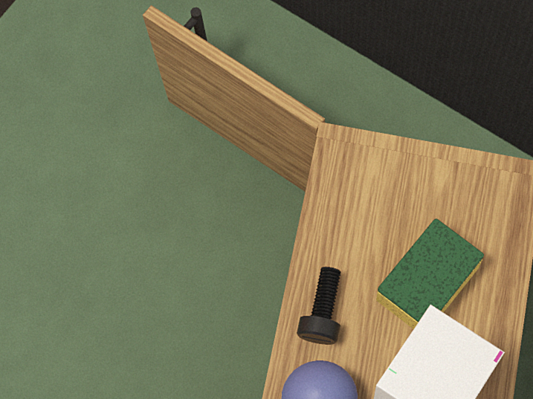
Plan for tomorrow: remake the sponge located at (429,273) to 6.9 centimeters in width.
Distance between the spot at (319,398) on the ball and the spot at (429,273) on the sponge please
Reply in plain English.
Straight-line distance, the spot at (319,398) on the ball to the spot at (429,273) on the sponge: 15.7 centimeters.

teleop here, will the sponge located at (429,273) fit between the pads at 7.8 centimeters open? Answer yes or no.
Yes

